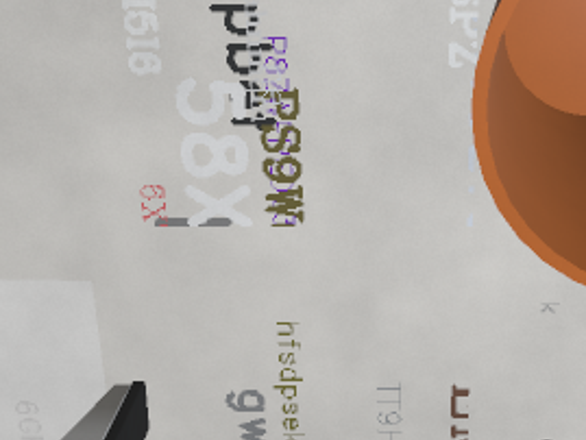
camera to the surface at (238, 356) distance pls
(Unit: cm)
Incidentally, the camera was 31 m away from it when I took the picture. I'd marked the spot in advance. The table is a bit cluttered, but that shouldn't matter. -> That 31 m doesn't fit this picture. I'd estimate 31 centimeters.
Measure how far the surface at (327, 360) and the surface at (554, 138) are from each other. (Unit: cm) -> 11.7 centimeters
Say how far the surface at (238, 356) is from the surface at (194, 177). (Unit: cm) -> 6.7 centimeters
